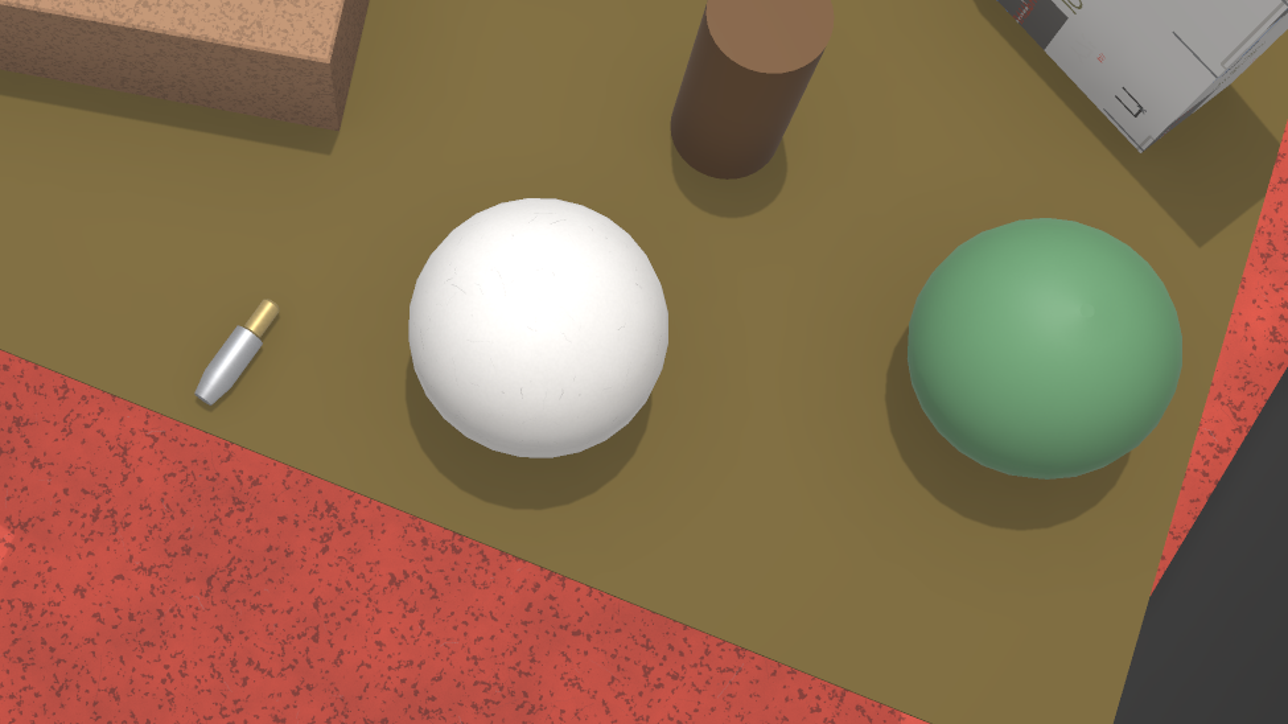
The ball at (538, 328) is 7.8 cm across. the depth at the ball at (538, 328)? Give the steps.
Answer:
Physical size ≈ 7.8 cm (given)
Opposite edges: (410, 328), (667, 328)
Size in pixels = 667 − 410 = 257 px
Focal length ≈ 1760 px
Depth = focal length × physical size ÷ size in pixels = 1760 × 7.8 ÷ 257 = 53.4 cm
